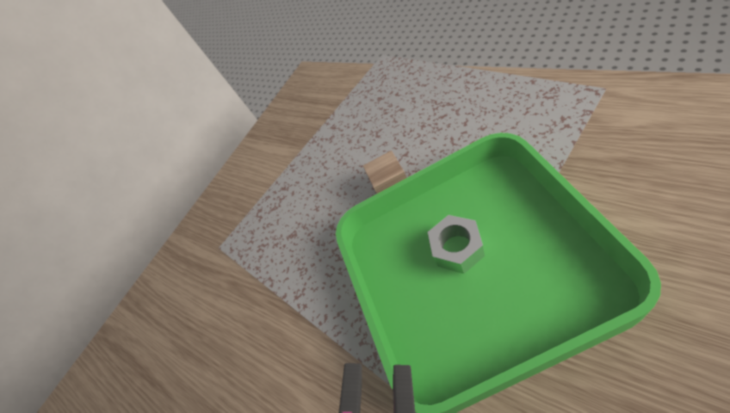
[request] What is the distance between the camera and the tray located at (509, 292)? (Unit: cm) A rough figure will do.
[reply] 27
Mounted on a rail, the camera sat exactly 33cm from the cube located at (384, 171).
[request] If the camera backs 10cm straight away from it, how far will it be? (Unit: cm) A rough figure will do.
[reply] 43
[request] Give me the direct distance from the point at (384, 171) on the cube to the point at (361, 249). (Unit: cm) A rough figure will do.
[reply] 7
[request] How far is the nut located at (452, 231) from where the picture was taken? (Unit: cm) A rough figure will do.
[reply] 29
